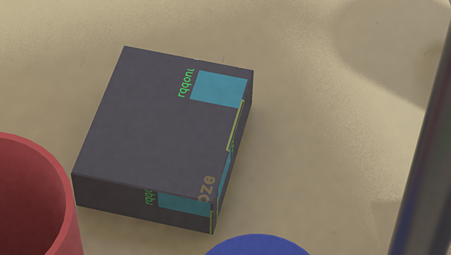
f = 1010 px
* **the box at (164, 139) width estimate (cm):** 8
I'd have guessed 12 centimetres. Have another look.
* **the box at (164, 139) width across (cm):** 8
